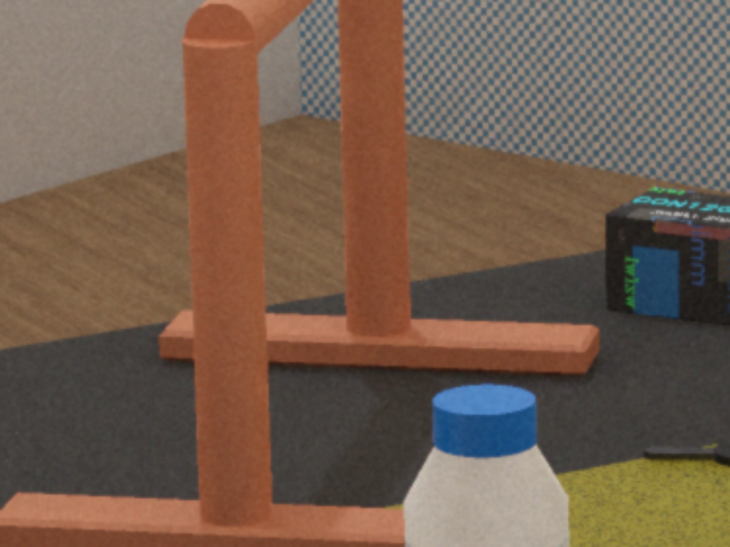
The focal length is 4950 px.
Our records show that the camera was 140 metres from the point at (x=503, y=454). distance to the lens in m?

I think there's been a mix-up: it looks like 1.43 metres, not 140 metres.

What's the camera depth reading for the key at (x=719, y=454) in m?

~1.7 metres.

